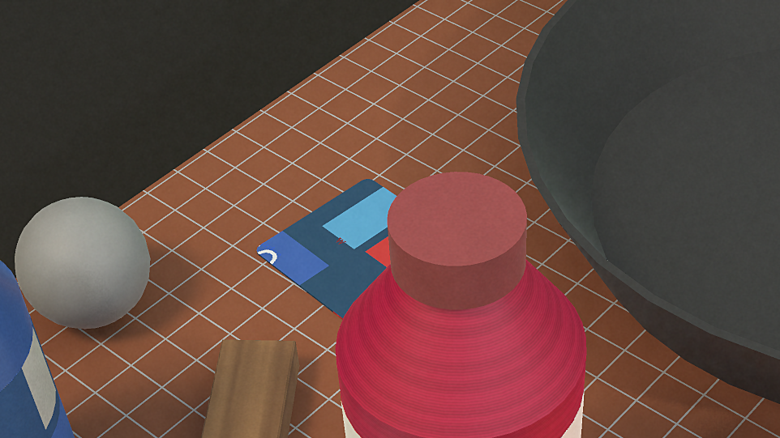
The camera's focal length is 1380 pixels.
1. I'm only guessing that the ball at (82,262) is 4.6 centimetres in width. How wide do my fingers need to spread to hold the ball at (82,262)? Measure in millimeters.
42 millimeters
